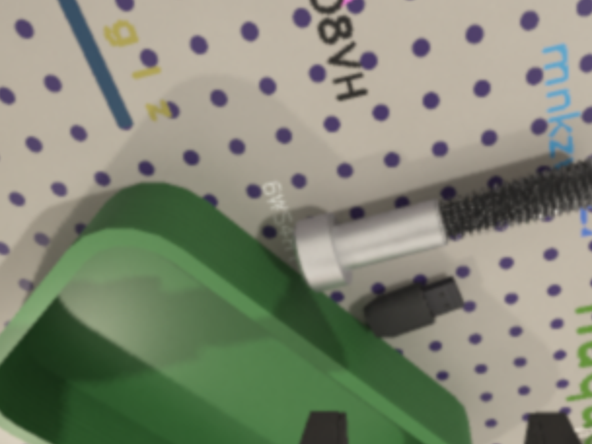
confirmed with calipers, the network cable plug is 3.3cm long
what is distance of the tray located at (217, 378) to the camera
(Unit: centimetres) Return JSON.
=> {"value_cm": 25.6}
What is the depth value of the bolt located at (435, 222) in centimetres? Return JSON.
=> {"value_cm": 19.6}
